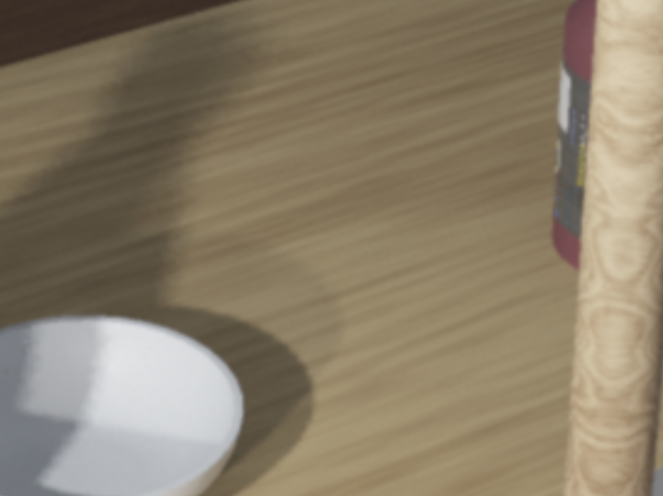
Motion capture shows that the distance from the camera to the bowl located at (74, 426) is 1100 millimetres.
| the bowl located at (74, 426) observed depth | 1100 millimetres |
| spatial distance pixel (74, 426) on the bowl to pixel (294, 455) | 84 millimetres |
